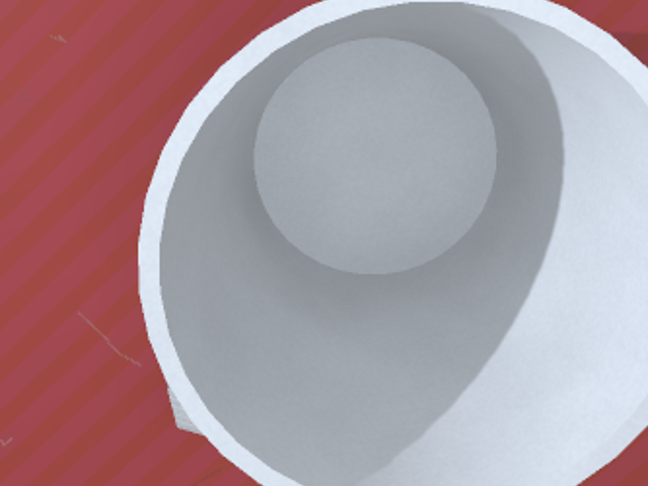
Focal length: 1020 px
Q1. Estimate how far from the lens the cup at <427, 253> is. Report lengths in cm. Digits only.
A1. 22.4

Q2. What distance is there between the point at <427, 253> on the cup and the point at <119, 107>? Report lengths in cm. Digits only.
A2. 7.3

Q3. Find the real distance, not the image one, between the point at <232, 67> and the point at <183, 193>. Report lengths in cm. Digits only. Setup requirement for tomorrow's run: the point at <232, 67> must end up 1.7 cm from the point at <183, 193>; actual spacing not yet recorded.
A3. 2.4

